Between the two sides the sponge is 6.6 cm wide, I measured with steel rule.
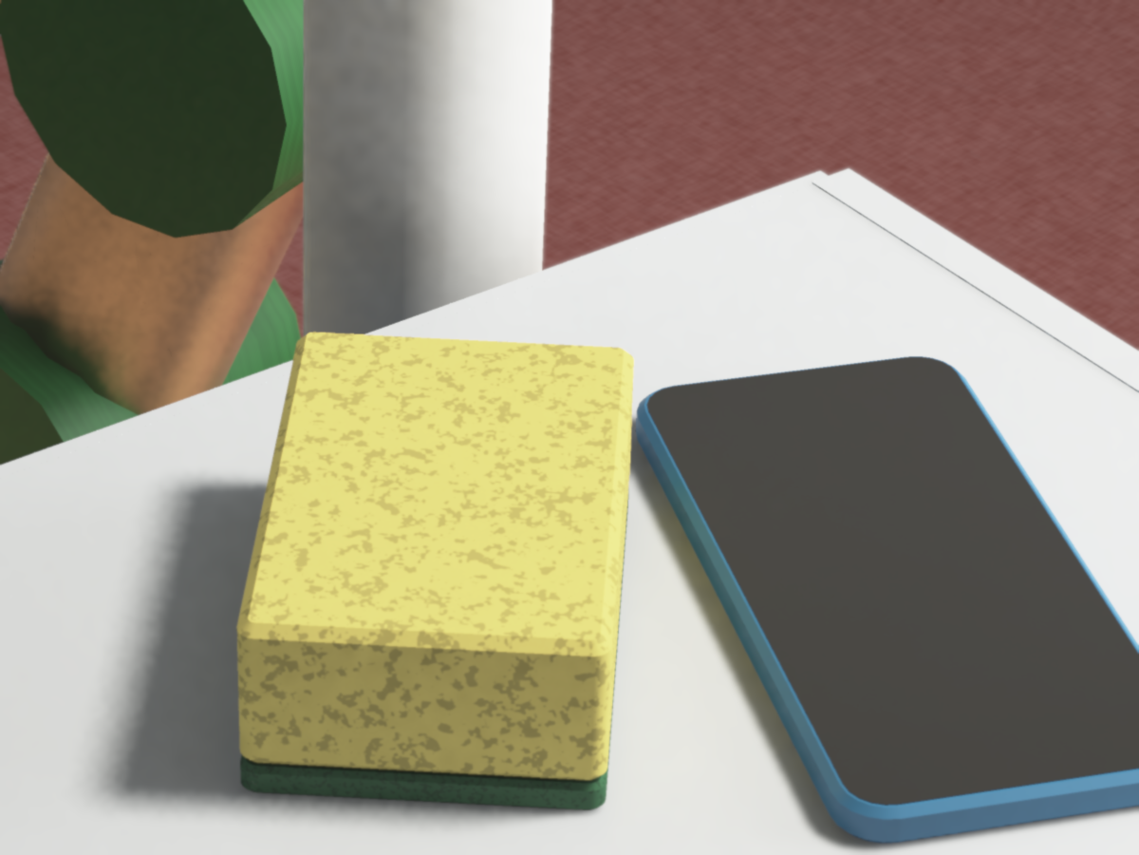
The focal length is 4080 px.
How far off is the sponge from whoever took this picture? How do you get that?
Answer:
Real size ~ 6.6 cm (your figure)
Edge pixels: (250, 560), (622, 579)
Size in pixels = sqrt((622 - 250)**2 + (579 - 560)**2) = 372 px
Distance = focal length * real size / size in pixels = 4080 * 6.6 / 372 = 72.4 cm
